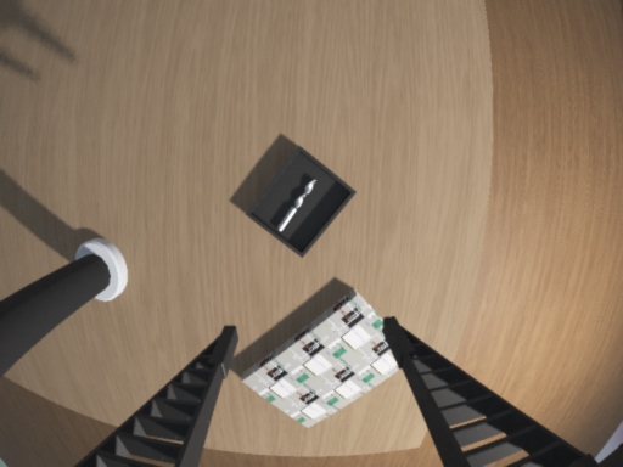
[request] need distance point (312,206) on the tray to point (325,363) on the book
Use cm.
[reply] Roughly 21 centimetres in a straight line.
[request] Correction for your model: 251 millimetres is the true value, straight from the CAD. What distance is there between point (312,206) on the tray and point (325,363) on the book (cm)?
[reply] Based on your figure, 25.1 centimetres.
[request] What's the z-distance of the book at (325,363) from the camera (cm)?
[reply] It's 44.2 centimetres away.
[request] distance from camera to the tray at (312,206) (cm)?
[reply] The depth is 40.8 centimetres.
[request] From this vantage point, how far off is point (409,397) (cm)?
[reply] Depth: 49.8 centimetres.
